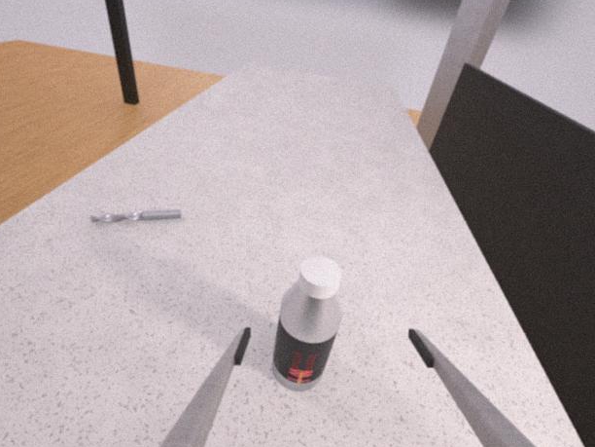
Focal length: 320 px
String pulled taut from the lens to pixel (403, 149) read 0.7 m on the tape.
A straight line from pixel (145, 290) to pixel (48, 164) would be 1.981 m long.
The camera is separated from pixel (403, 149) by 0.7 m.
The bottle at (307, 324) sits 0.201 m from the camera.
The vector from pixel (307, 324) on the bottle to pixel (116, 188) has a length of 0.364 m.
